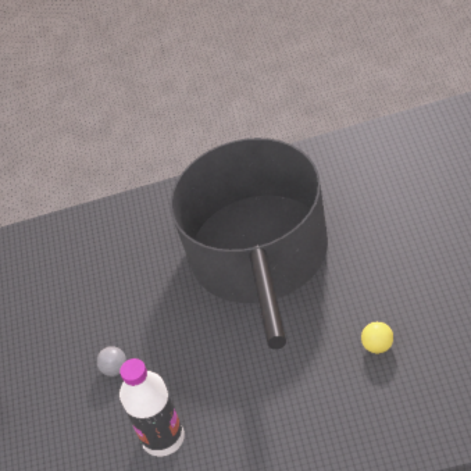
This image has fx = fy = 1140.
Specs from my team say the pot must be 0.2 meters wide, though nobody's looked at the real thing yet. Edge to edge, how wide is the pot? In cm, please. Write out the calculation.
Depth ≈ 154.9 cm
Edge pixels: (191, 162), (314, 274)
Span in pixels = √((314 - 191)² + (274 - 162)²) = 166 px
Real span = depth · span in pixels / focal length = 154.9 · 166 / 1140 = 22.6 cm
